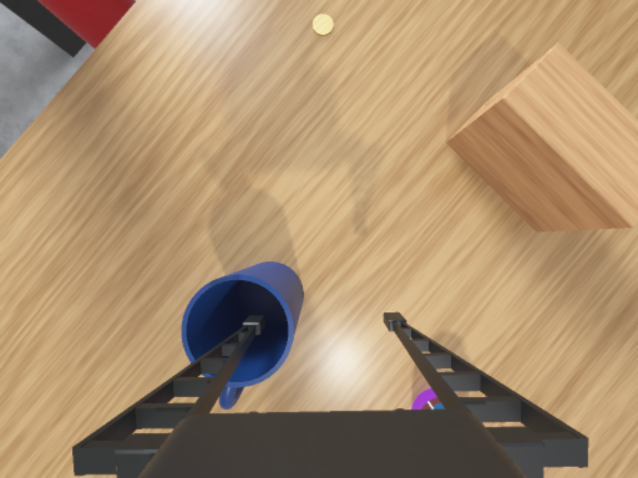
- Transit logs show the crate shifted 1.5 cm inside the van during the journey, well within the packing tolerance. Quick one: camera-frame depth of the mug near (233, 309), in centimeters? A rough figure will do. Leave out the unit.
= 24
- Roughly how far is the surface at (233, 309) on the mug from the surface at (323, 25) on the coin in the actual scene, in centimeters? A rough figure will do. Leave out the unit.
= 29
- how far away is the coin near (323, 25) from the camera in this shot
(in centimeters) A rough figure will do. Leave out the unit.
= 26
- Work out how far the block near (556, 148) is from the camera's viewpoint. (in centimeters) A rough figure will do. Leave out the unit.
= 18
